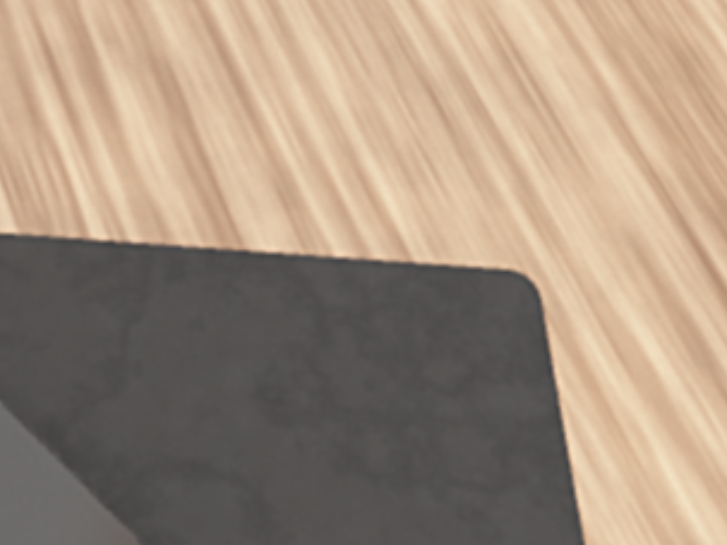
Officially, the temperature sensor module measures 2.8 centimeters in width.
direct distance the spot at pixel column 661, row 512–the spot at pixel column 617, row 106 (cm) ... 14
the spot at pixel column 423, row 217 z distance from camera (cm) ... 39.3
